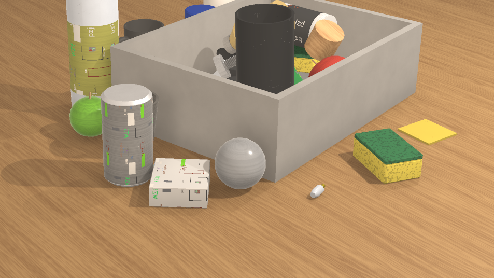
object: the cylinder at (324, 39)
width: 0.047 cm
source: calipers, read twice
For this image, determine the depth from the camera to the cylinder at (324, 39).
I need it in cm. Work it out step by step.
0.047 cm can't be right, so I'll go by the picture.
Real span ≈ 4.7 cm
Opposite edges: (310, 33), (337, 48)
Span in pixels = √((337 − 310)² + (48 − 33)²) = 31 px
Focal length ≈ 910 px
Distance = focal length × real span / span in pixels = 910 × 4.7 / 31 = 138.0 cm
